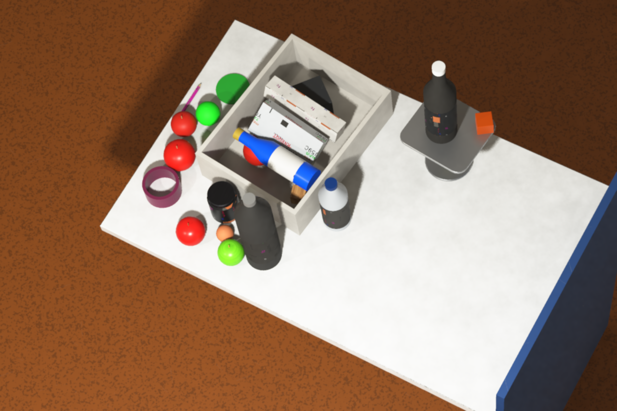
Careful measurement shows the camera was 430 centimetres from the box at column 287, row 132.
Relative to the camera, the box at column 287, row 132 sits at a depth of 430 centimetres.
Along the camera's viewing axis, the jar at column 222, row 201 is 426 centimetres out.
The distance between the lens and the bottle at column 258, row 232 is 408 centimetres.
